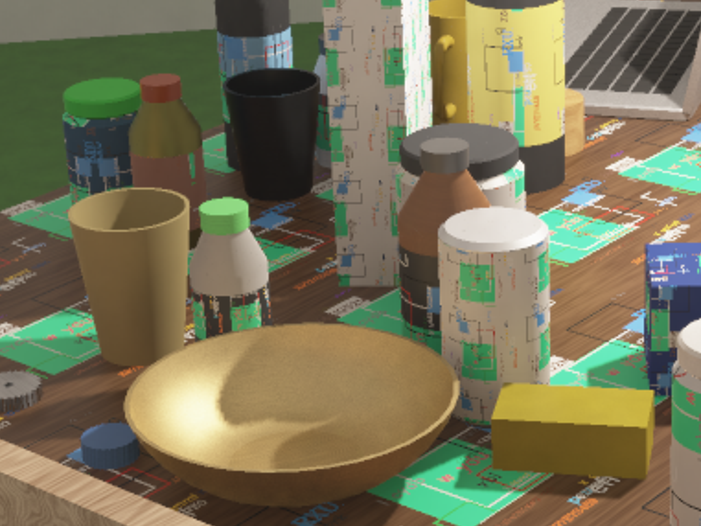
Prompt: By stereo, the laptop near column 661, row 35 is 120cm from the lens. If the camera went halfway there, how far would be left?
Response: Going by the figure you gave, it's 60cm.

